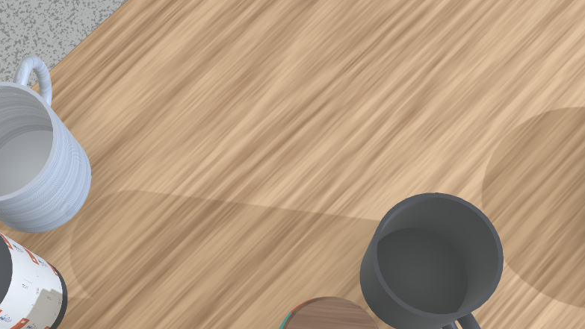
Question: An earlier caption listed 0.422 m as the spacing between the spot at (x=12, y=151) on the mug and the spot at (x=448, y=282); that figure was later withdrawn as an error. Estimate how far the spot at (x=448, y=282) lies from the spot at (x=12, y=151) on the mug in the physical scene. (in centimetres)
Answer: 35.1 centimeters

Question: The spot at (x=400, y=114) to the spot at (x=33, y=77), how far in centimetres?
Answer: 95.7 centimeters

